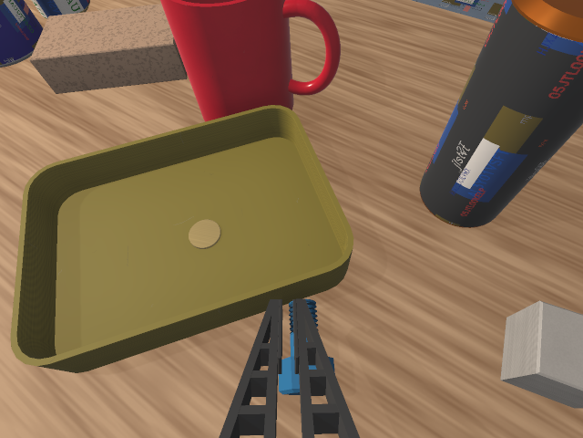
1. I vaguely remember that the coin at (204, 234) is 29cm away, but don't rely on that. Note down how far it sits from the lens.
22.7cm
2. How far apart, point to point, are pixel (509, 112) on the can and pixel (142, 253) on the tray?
21.6cm
